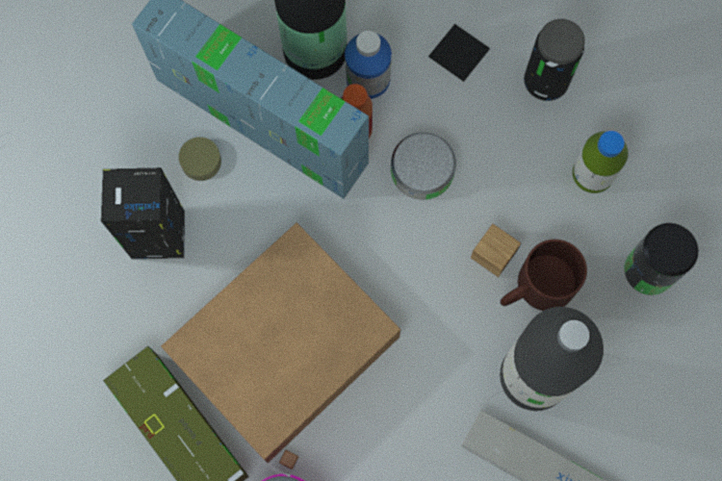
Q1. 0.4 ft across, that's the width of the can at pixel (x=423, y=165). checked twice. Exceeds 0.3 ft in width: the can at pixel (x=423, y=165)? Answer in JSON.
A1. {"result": true}

